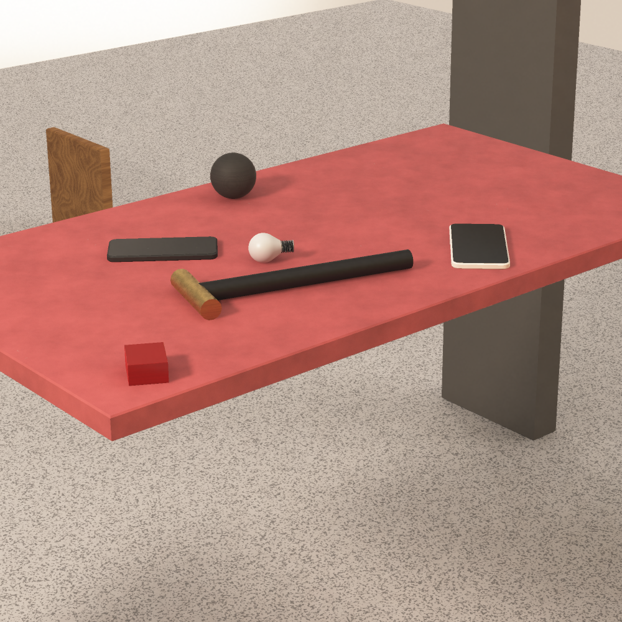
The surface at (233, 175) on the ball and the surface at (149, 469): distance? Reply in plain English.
A straight line from the surface at (233, 175) on the ball to the surface at (149, 469) would be 132 centimeters long.
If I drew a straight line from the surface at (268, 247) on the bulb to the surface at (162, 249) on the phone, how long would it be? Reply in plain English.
The vector from the surface at (268, 247) on the bulb to the surface at (162, 249) on the phone has a length of 15 centimeters.
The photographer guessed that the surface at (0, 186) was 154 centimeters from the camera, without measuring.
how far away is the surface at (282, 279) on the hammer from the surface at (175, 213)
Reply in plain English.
As the crow flies, the surface at (282, 279) on the hammer to the surface at (175, 213) is 34 centimeters.
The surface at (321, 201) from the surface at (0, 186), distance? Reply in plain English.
The Euclidean distance from the surface at (321, 201) to the surface at (0, 186) measures 318 centimeters.
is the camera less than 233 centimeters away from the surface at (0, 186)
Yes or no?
No.
